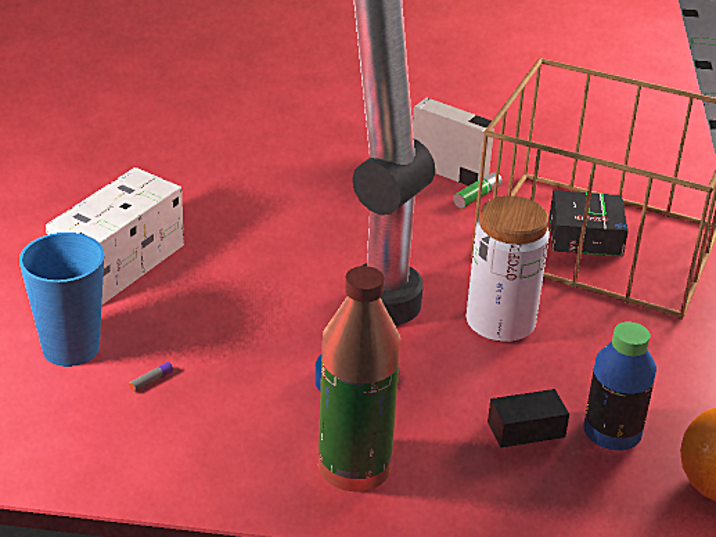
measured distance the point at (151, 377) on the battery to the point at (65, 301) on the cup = 4.3in
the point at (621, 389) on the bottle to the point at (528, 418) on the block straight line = 3.3in
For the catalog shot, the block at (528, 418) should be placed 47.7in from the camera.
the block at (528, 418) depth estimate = 46.5in
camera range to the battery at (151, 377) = 48.5in
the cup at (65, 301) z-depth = 47in
